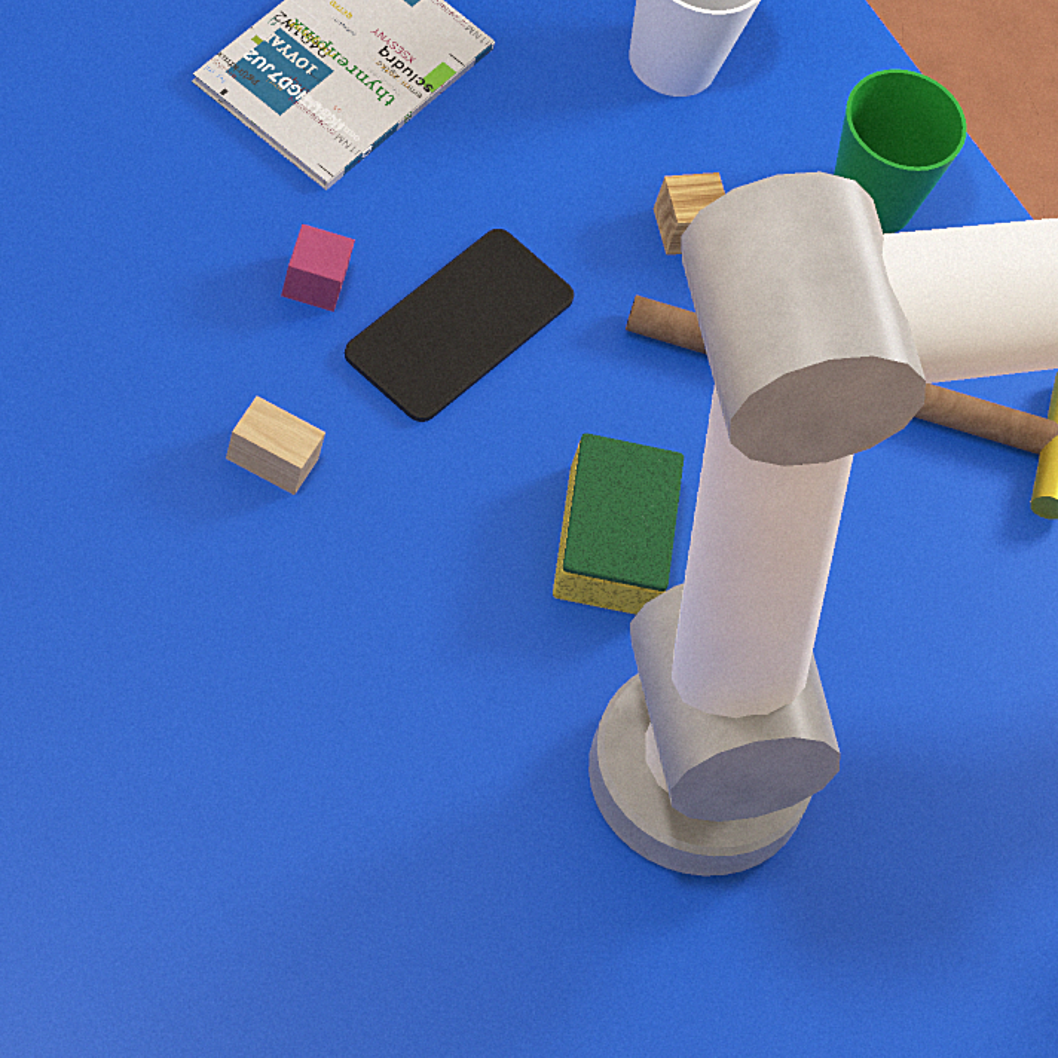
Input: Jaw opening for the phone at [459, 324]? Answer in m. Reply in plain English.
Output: I'd put it at 0.08 meters.
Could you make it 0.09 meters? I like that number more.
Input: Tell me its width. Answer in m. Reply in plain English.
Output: I'd say 0.08 meters.
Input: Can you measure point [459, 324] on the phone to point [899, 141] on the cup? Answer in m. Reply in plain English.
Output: Straight line: 0.35 meters.
